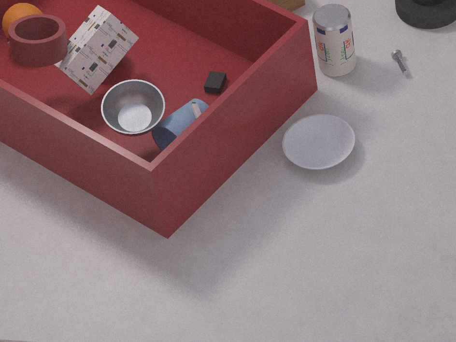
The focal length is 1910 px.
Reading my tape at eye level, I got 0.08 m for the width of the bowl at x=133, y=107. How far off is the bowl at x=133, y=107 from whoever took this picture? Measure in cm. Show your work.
True span = 8.0 cm (given)
Edge pixels: (111, 129), (154, 86)
Apparent span = √((154 - 111)² + (129 - 86)²) = 61 px
Depth = focal length × true span / apparent span = 1910 × 8.0 / 61 = 250.5 cm
